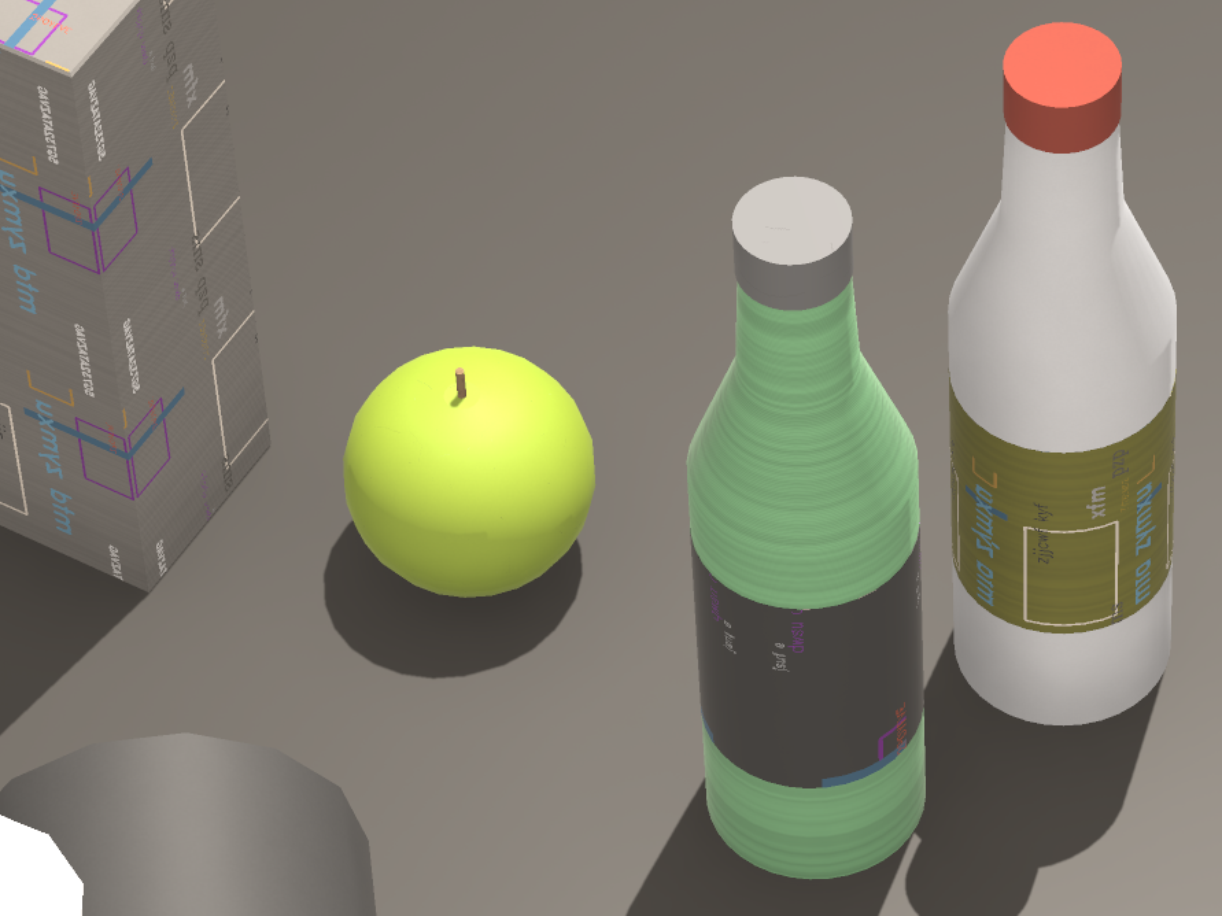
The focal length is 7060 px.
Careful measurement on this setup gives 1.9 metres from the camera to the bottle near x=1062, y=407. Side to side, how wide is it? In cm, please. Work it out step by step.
Distance ≈ 190.0 cm (as stated)
Opposite edges: (949, 373), (1176, 373)
Size in pixels = 1176 - 949 = 227 px
Actual size = distance * size in pixels / focal length = 190.0 * 227 / 7060 = 6.1 cm
